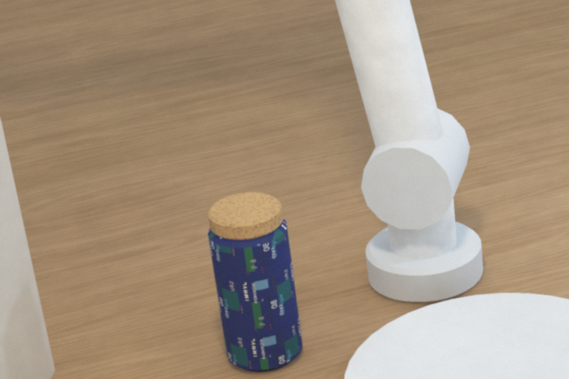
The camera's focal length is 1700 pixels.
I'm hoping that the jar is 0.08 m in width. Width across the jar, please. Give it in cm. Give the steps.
Distance from the camera ≈ 140.2 cm
Opposite edges: (216, 287), (293, 277)
Apparent span = √((293 − 216)² + (287 − 277)²) = 78 px
Physical span = distance from the camera × apparent span / focal length = 140.2 × 78 / 1700 = 6.4 cm
